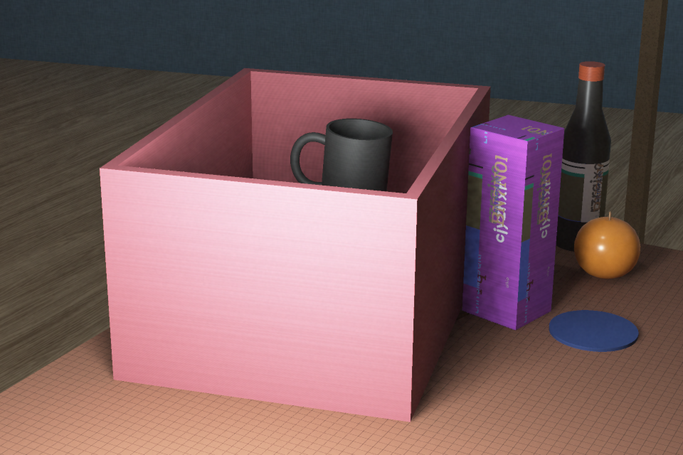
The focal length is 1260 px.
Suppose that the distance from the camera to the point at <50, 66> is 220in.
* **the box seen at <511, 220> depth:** 53in.
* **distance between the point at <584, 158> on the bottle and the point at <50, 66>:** 173in.
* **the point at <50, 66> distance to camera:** 220in.
